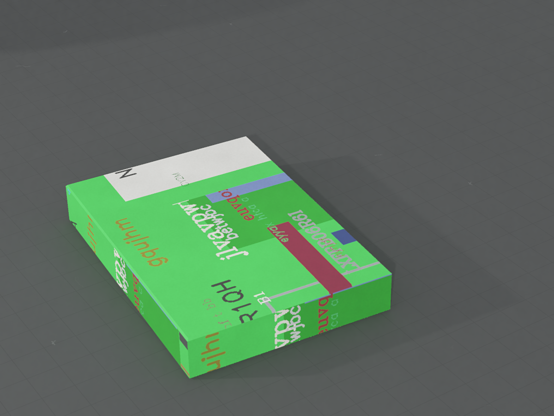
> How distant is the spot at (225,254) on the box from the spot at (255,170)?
About 0.072 metres apart.
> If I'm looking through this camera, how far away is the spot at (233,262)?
0.595 metres, roughly.
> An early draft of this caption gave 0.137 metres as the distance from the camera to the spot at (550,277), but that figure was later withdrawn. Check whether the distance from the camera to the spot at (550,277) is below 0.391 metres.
no
